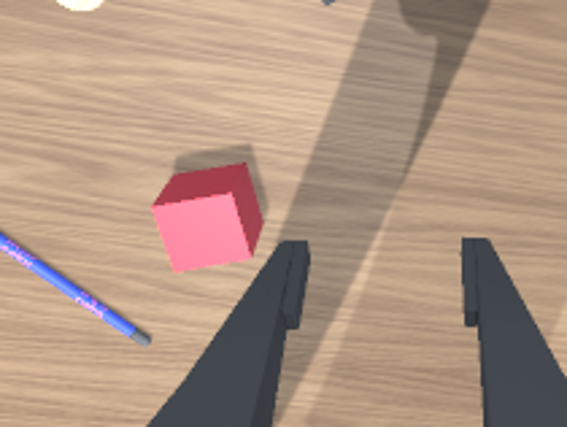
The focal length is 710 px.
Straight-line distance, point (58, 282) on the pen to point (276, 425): 18 centimetres.
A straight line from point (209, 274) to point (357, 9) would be 20 centimetres long.
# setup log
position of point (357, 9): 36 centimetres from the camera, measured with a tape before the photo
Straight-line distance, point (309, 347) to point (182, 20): 21 centimetres.
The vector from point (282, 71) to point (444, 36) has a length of 9 centimetres.
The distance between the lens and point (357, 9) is 36 centimetres.
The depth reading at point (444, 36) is 36 centimetres.
